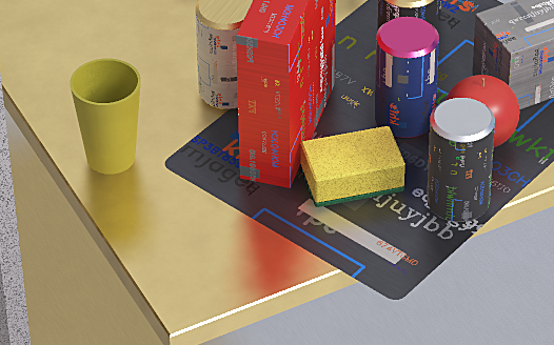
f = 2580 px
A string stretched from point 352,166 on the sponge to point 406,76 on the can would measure 0.11 m.
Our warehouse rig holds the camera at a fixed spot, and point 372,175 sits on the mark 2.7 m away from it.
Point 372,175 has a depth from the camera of 2.7 m.
